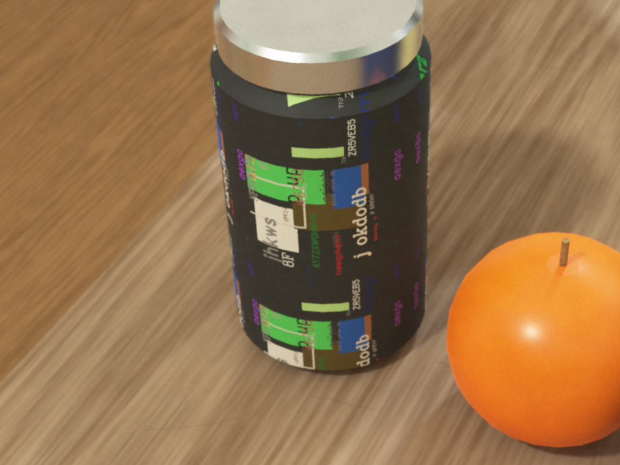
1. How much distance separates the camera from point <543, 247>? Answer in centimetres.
40.6 cm or so.
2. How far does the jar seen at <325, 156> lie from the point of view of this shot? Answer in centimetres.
Close to 38.7 cm.
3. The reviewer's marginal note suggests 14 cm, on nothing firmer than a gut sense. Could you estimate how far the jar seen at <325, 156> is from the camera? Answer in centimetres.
Close to 38.7 cm.
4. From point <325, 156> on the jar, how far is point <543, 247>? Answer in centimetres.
I get 7.8 cm.
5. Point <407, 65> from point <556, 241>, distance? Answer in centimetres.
My estimate is 7.8 cm.
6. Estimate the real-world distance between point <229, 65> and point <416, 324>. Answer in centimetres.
About 12.9 cm apart.
